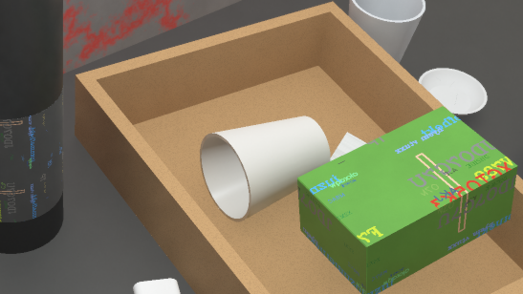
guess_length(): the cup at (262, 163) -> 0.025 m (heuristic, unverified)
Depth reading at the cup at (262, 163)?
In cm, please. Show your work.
Physical size ≈ 11.9 cm
Opposite edges: (205, 181), (330, 157)
Apparent size = √((330 − 205)² + (181 − 157)²) = 127 px
Focal length ≈ 1050 px
Distance = focal length × physical size / apparent size = 1050 × 11.9 / 127 = 98.4 cm
